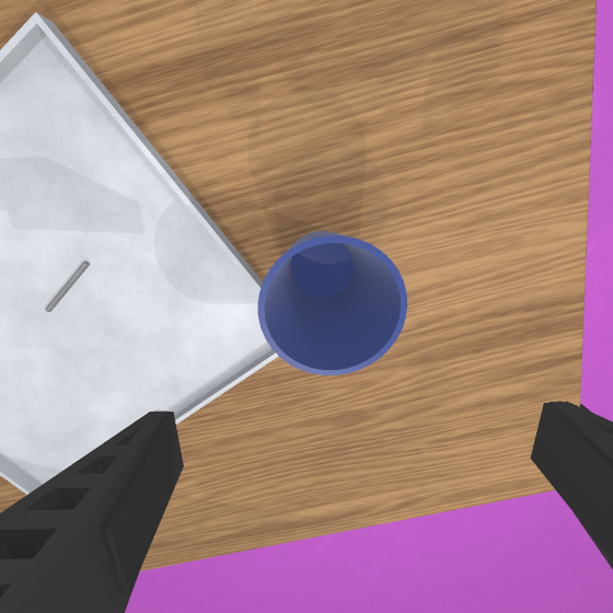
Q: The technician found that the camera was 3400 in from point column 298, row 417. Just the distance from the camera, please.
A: It looks closer to 10.9 in, so I'd double-check that 3400 in.
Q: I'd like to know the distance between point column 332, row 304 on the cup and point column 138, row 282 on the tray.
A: Approximately 5 in.
